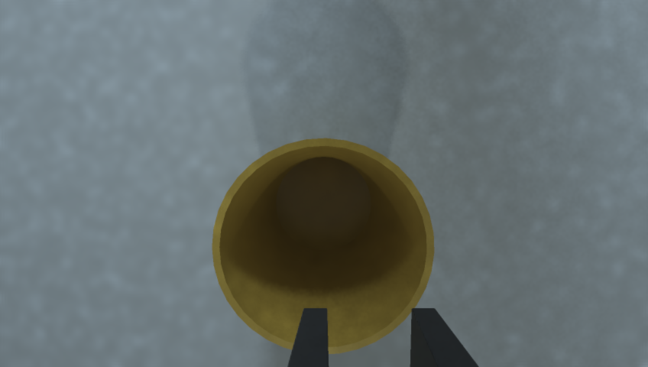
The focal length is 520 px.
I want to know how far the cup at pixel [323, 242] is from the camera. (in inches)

12.2 inches

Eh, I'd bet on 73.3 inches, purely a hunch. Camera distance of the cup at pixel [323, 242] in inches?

12.2 inches

